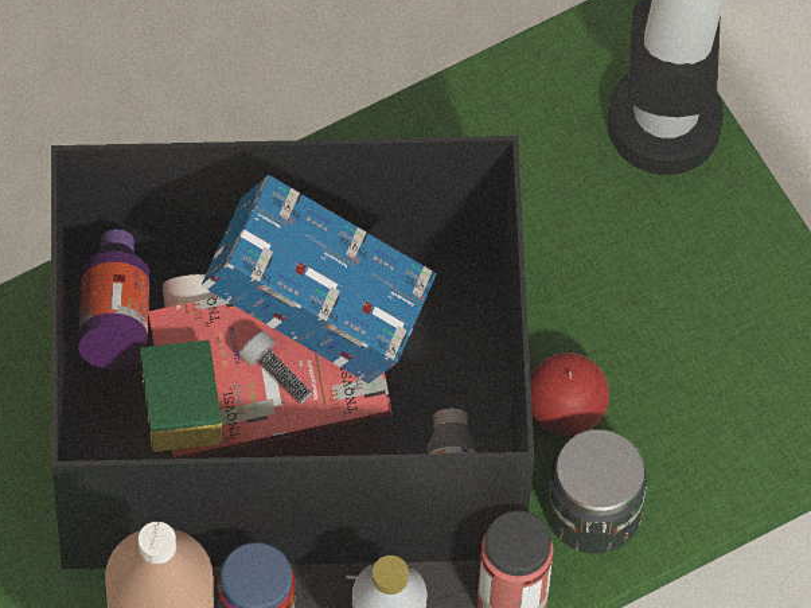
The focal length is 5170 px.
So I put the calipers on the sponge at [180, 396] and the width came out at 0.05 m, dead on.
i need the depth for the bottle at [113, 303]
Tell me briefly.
The depth is 3.6 m.
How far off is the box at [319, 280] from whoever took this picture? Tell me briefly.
The depth is 3.53 m.
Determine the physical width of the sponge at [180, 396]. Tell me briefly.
0.05 m
